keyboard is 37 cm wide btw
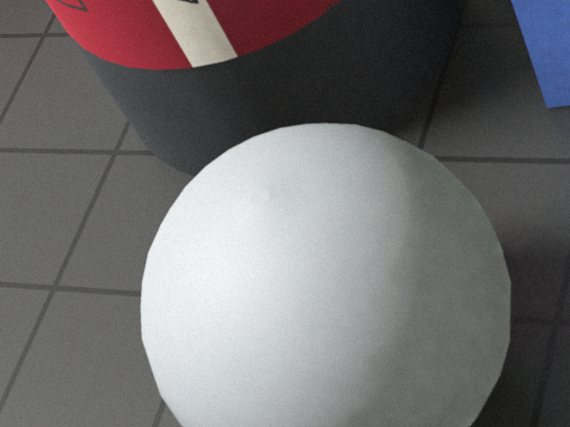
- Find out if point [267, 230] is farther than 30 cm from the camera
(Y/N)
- N
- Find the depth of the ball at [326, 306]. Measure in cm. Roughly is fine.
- It's roughly 22 cm from the lens.
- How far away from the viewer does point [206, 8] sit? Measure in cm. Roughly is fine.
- The camera is 29 cm from point [206, 8].
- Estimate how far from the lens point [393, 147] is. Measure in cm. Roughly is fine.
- Somewhere near 24 cm.
